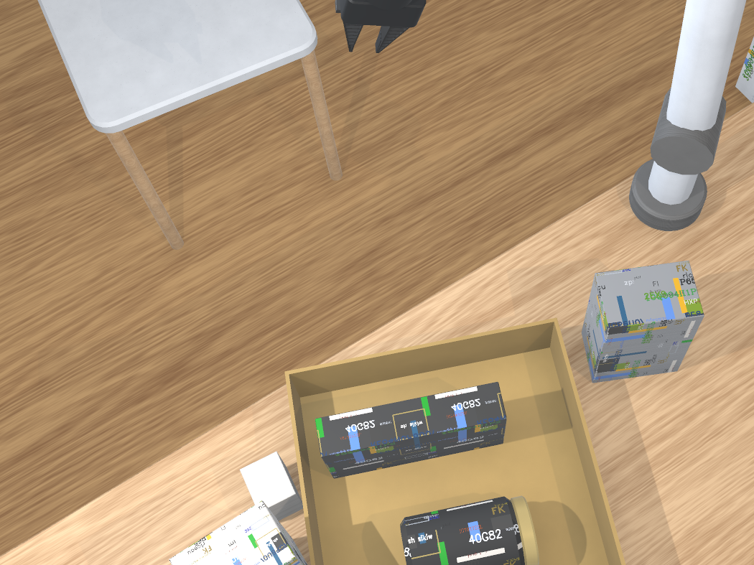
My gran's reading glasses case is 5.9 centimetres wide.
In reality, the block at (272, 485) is 4.4 centimetres wide.
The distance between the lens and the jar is 96 centimetres.
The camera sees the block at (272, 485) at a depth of 100.9 centimetres.
